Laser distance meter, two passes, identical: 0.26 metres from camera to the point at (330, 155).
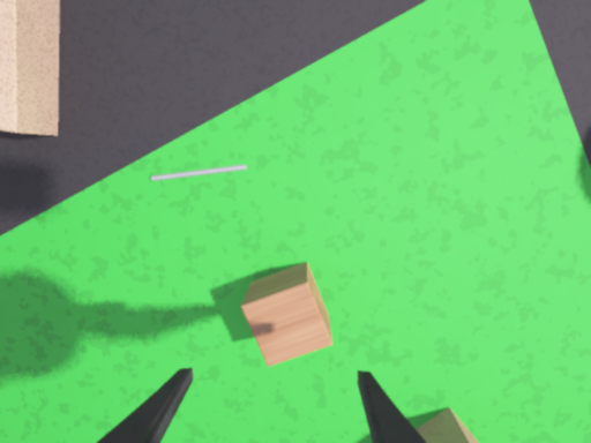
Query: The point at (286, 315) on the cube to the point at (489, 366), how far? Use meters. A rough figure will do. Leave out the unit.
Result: 0.18
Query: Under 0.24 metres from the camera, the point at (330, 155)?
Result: No
